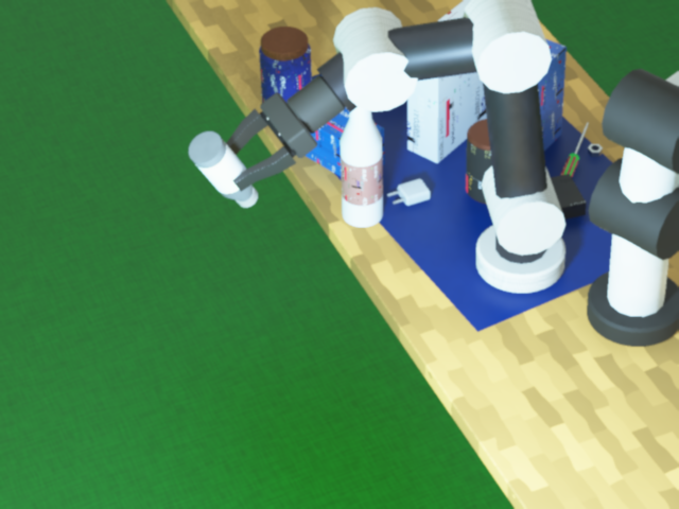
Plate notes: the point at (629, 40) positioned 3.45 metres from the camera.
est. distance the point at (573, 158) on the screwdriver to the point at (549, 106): 0.07 metres
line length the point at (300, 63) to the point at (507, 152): 0.37 metres
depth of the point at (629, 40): 3.45 metres
